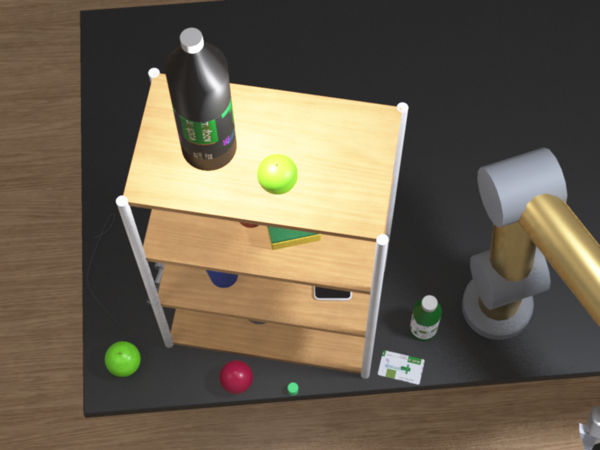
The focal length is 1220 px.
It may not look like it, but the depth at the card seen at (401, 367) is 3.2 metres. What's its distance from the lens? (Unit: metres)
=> 3.2 metres
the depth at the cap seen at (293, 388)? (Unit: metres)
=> ~3.15 metres
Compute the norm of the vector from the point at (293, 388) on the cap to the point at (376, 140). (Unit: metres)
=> ~0.91 metres
